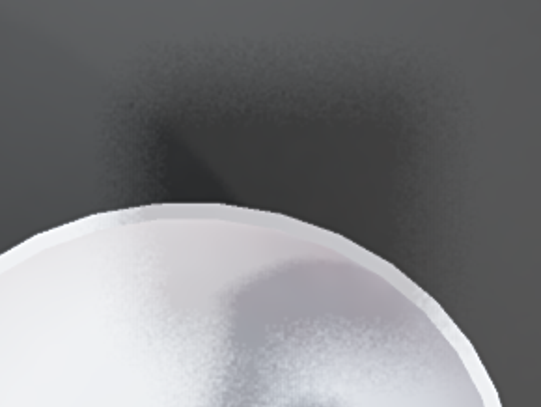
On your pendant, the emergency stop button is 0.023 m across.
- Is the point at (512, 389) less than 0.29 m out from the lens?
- Yes.
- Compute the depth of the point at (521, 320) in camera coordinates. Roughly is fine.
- 0.23 m.
